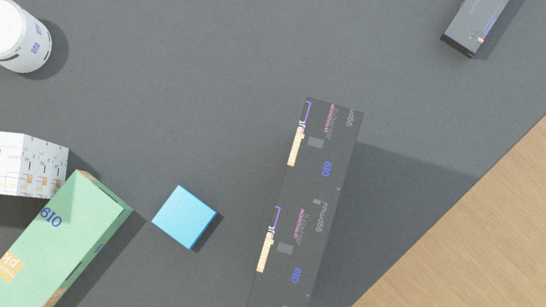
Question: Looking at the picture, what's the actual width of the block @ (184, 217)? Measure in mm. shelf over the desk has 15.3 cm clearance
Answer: 55 mm

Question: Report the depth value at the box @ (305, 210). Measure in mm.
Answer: 949 mm

